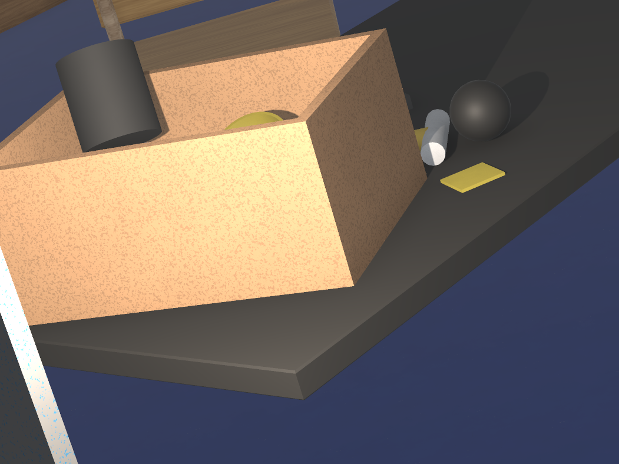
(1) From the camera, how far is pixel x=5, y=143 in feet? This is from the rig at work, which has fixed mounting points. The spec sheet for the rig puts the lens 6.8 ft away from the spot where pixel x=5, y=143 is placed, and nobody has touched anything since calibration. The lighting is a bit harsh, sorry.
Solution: 6.8 ft
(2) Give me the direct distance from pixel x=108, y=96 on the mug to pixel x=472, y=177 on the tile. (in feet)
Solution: 1.3 ft
